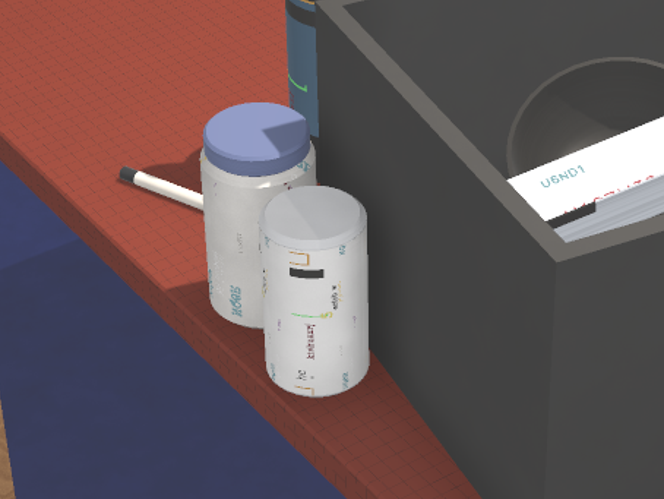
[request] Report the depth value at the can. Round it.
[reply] about 120 cm
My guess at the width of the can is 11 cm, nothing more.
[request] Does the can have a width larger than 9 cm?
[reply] nope
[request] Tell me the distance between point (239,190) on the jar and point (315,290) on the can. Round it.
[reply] about 9 cm
